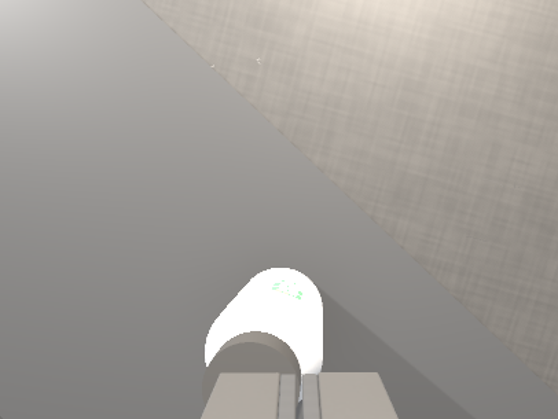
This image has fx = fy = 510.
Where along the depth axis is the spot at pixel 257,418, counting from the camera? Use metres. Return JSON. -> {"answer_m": 0.065}
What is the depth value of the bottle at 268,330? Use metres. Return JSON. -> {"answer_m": 0.168}
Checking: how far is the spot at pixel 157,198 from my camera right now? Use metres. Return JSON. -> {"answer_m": 0.27}
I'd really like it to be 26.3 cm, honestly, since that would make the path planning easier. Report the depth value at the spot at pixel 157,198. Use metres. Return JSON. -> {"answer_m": 0.27}
